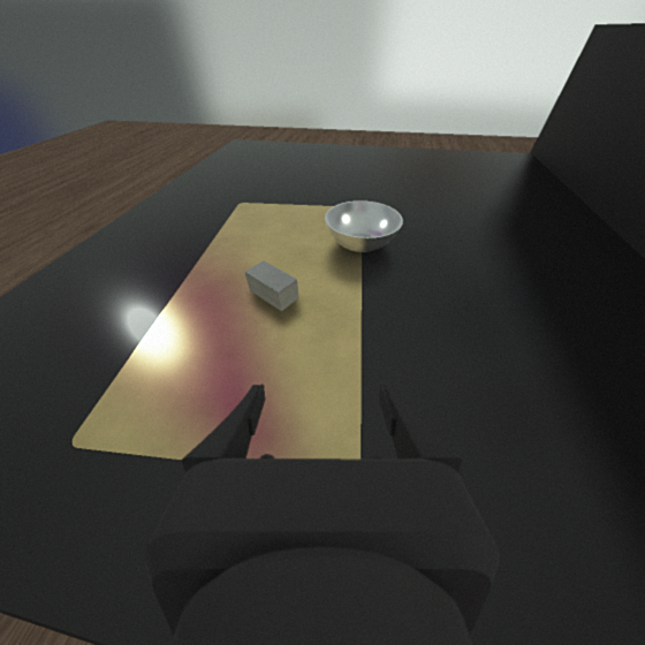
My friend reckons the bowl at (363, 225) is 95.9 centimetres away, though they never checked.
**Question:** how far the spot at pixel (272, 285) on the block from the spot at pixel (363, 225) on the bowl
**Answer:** Approx. 25.3 centimetres.

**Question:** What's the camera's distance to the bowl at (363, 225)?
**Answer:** Approx. 50.5 centimetres.

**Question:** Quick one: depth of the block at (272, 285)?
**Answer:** Approx. 35.1 centimetres.

